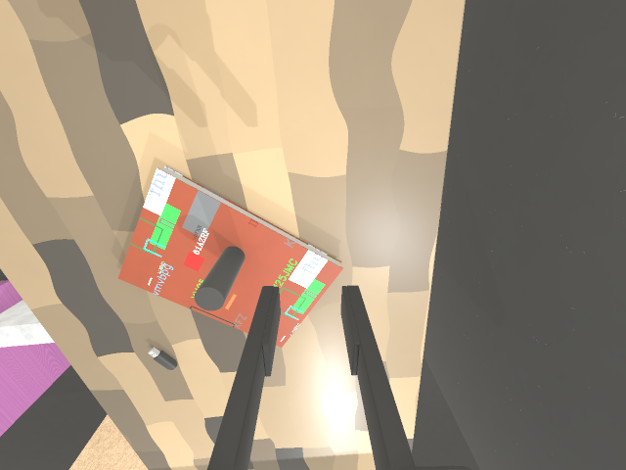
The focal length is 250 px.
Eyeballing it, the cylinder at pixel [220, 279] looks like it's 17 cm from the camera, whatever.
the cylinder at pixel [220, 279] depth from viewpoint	22.2 cm
